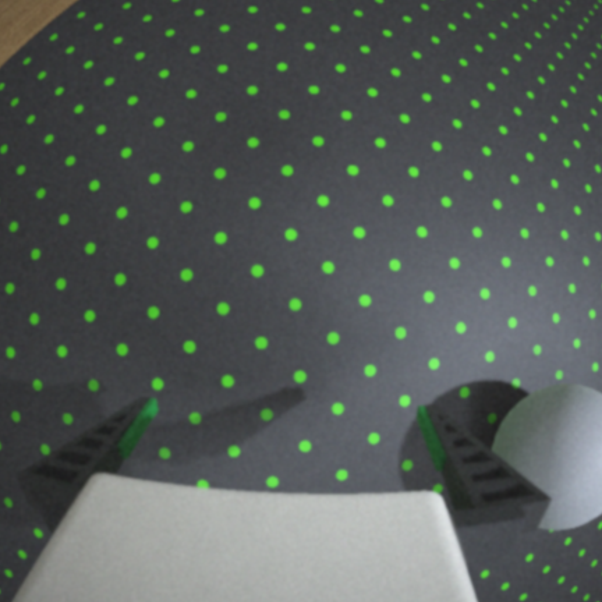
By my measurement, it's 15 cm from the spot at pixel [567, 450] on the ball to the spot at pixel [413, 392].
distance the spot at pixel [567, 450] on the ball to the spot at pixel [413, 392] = 15 cm.
